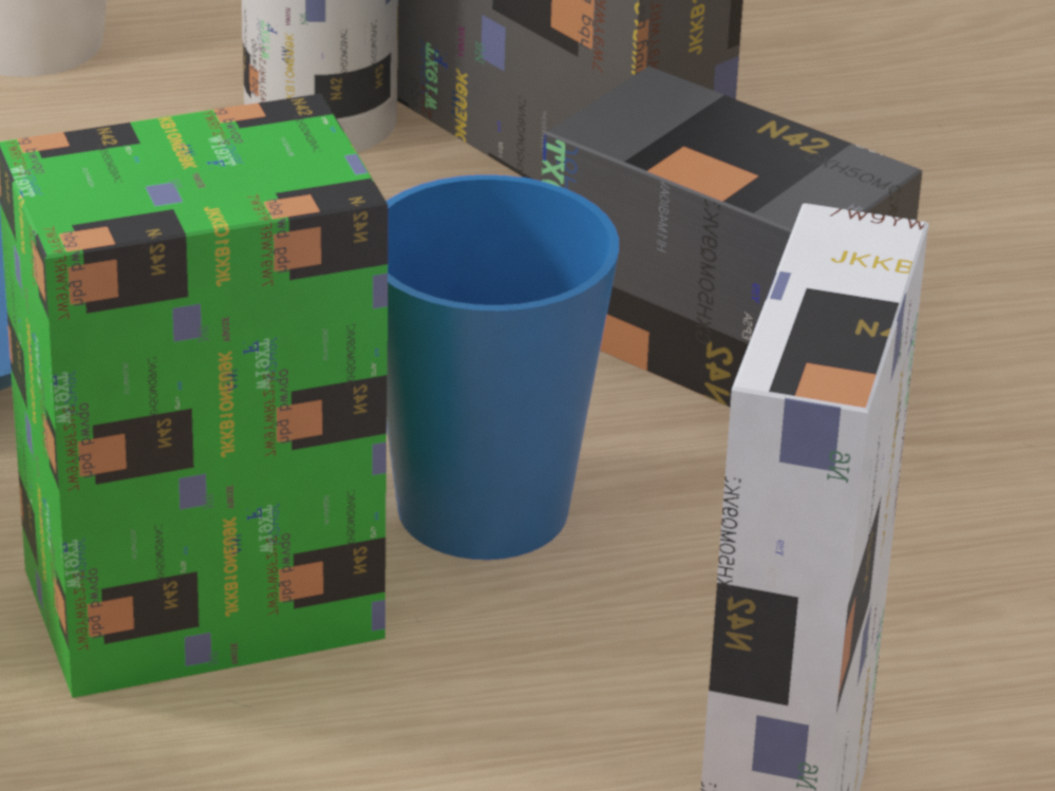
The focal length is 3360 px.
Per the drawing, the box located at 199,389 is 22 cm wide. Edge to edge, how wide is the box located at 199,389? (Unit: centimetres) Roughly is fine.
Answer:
22 cm
